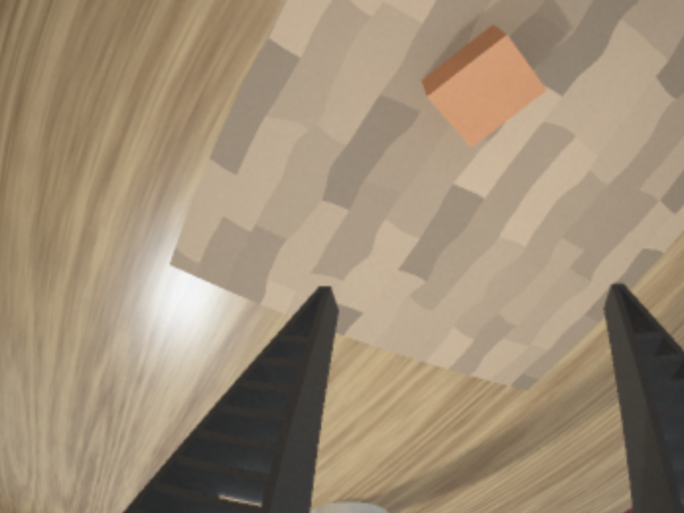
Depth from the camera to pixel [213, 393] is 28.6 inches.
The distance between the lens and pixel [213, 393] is 28.6 inches.
